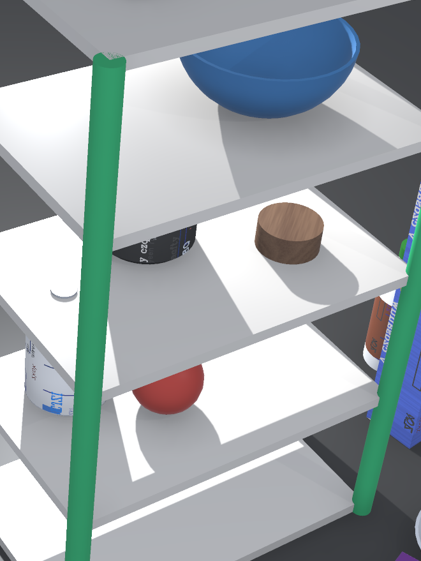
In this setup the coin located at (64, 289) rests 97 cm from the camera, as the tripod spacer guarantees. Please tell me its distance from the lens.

97 cm

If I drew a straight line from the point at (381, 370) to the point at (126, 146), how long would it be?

42 cm

